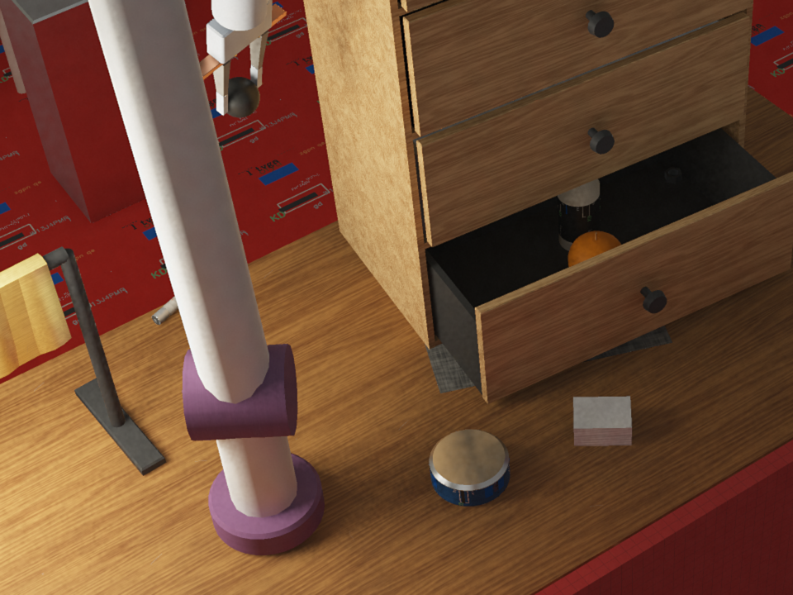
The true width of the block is 0.06 m.
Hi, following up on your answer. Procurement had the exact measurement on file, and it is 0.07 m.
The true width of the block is 0.07 m.
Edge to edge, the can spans 0.1 m.
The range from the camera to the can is 2.03 m.
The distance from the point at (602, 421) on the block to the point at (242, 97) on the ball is 0.59 m.
